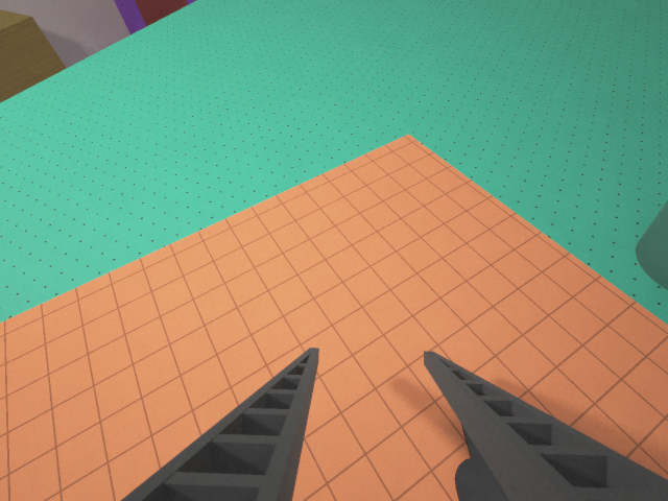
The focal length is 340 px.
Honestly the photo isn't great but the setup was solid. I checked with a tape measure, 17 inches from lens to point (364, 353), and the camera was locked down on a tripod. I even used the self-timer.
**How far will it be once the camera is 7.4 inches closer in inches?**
9.6 inches.

